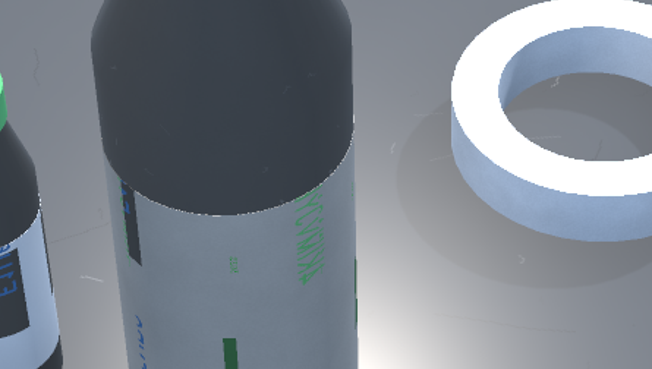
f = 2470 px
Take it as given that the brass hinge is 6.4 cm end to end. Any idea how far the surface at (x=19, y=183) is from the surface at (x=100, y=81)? 10.3 cm
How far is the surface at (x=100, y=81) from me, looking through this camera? 70.7 cm
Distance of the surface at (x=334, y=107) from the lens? 71 cm
